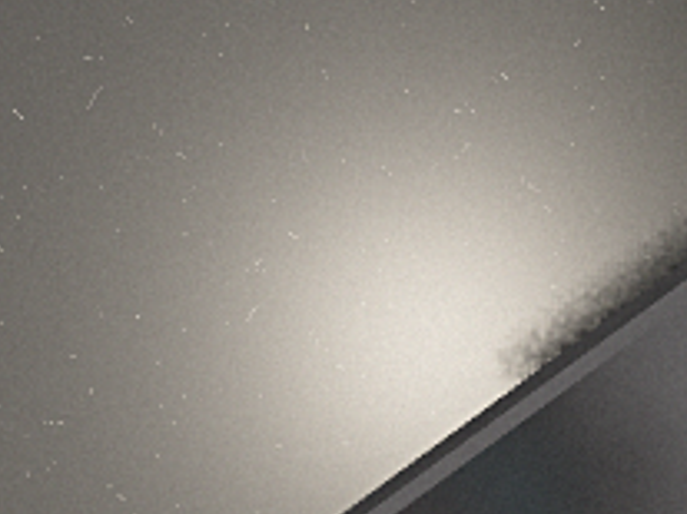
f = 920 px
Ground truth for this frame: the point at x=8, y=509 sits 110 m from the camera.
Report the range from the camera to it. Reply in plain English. Roughly 110.8 centimeters. The 110 m figure must have the wrong number or unit.
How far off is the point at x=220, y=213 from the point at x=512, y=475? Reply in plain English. About 95 centimeters apart.
